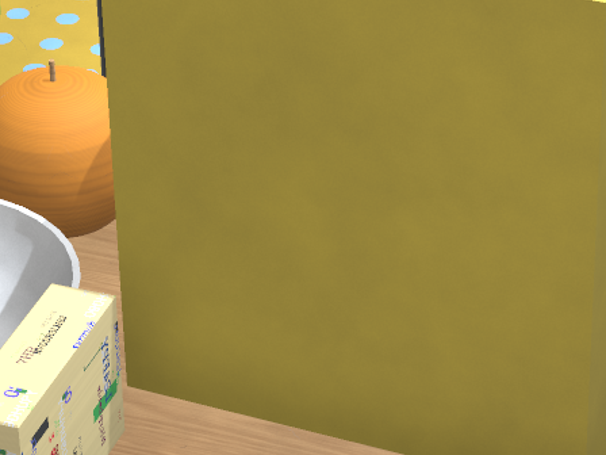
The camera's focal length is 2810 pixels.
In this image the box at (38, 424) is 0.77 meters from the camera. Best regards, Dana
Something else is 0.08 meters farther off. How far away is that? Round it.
0.85 meters
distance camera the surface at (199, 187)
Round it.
roughly 0.8 meters
